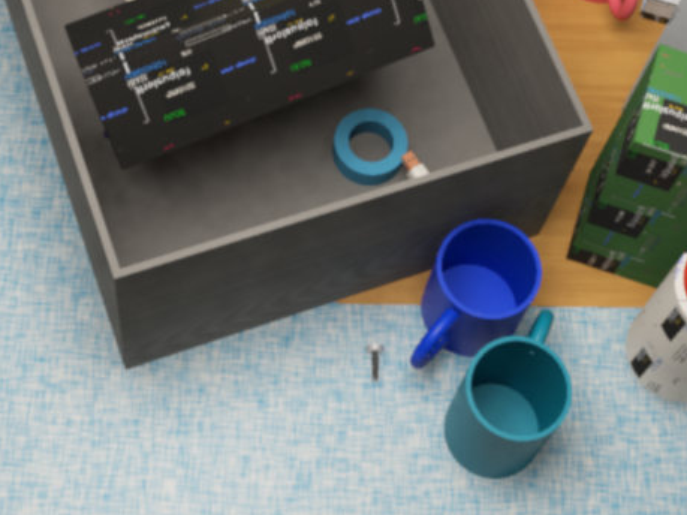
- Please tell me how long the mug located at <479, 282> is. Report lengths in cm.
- 9.6 cm
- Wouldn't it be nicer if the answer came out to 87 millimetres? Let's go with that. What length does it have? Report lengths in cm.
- 9.6 cm
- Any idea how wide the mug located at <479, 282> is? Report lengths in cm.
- 6.7 cm
